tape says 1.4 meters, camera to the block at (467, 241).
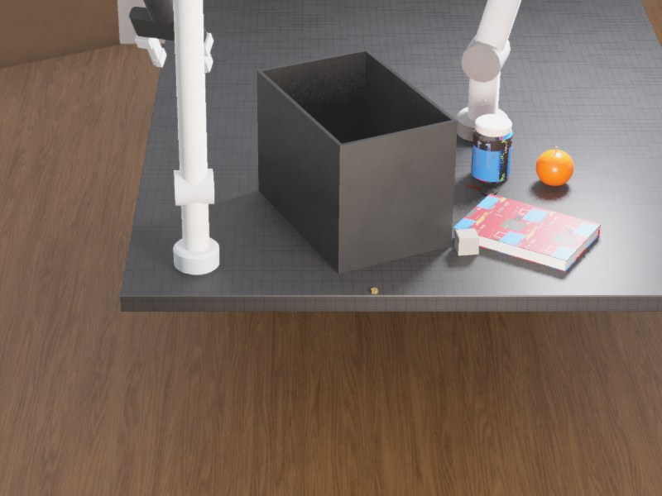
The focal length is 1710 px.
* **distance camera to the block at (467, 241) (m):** 1.4
